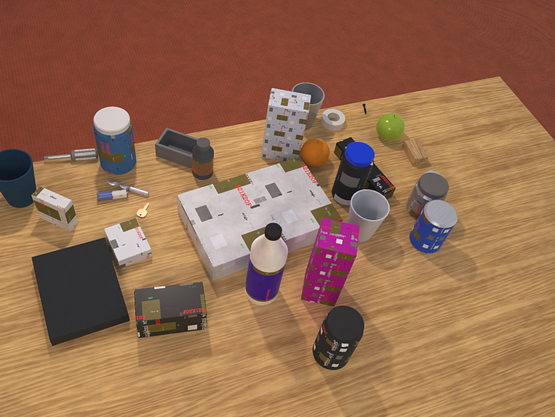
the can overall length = 12.3 centimetres.
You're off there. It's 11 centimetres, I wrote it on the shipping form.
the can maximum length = 11 centimetres.
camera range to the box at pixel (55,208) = 102 centimetres.
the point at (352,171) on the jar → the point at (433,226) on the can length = 18.4 centimetres.
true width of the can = 6.3 centimetres.
